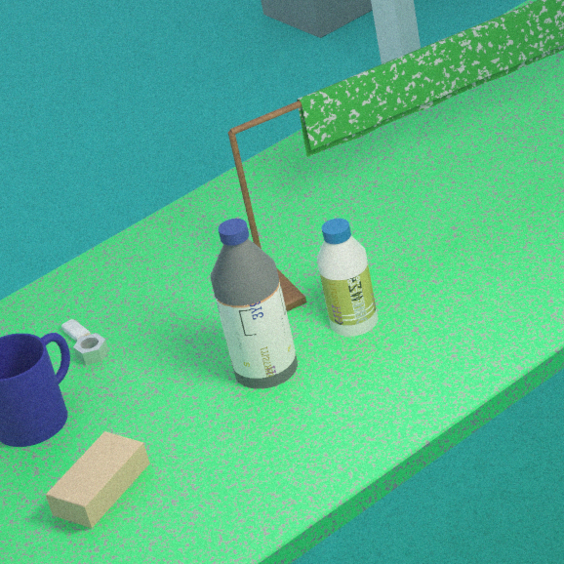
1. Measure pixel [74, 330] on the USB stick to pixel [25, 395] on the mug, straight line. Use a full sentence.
The direct distance between pixel [74, 330] on the USB stick and pixel [25, 395] on the mug works out to 0.19 m.
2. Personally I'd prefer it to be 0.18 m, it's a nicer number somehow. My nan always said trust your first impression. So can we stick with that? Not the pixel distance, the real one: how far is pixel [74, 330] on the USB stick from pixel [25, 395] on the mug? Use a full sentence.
The 3D distance between pixel [74, 330] on the USB stick and pixel [25, 395] on the mug comes to 0.19 m.
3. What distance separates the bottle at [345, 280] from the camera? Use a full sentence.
The range from the camera to the bottle at [345, 280] is 1.82 m.
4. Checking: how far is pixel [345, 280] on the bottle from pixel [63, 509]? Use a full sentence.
Taking depth into account, pixel [345, 280] on the bottle and pixel [63, 509] are 0.39 m apart.
